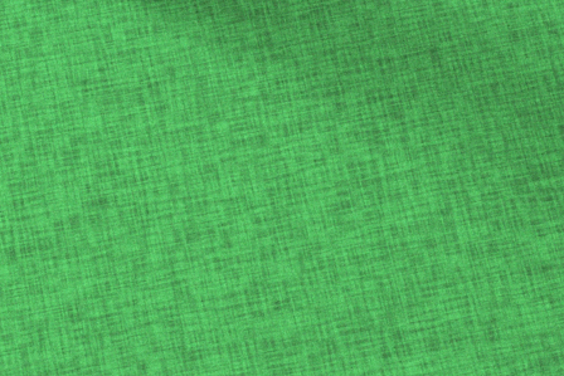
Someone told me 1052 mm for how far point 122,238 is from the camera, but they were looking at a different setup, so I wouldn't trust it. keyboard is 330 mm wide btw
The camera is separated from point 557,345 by 779 mm.
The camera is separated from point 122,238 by 791 mm.
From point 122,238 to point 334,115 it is 106 mm.
